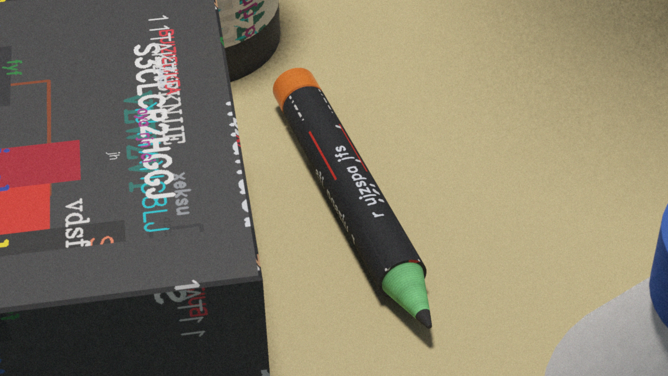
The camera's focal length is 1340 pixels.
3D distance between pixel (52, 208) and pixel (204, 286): 43 mm.
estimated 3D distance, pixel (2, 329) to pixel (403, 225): 155 mm.
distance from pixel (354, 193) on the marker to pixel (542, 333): 69 mm.
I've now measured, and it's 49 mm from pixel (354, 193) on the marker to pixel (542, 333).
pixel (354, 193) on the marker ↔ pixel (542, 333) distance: 49 mm.
